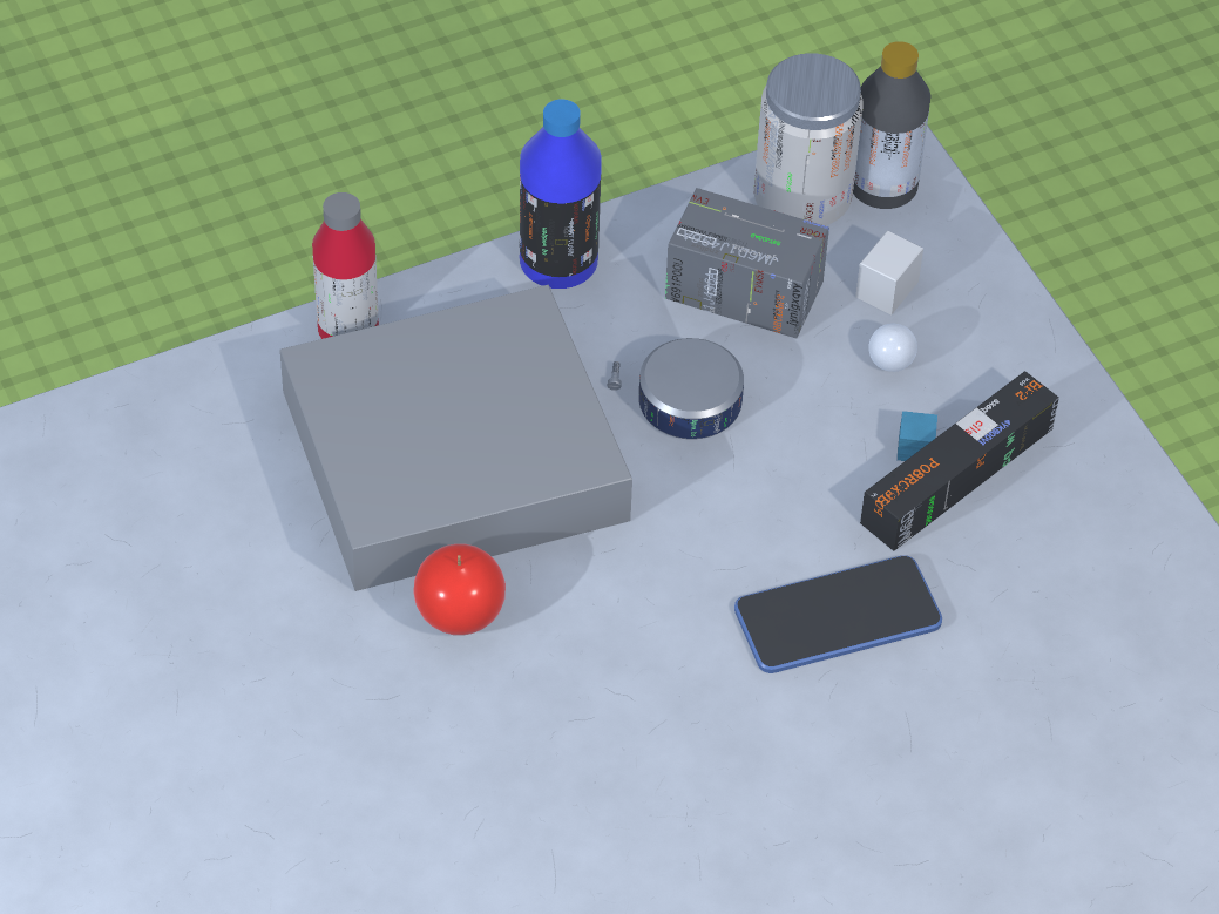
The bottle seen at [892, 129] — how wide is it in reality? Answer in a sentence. The width of the bottle seen at [892, 129] is 0.05 meters.
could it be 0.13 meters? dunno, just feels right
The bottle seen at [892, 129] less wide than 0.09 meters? yes
